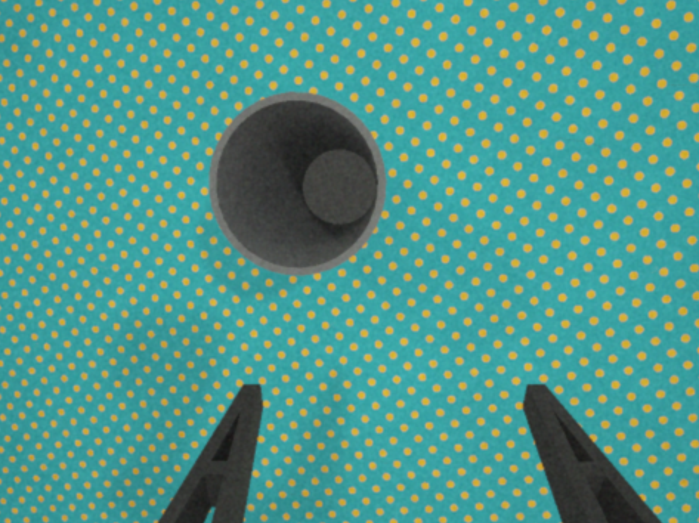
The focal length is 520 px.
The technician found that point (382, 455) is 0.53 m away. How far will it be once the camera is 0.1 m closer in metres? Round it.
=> 0.43 m
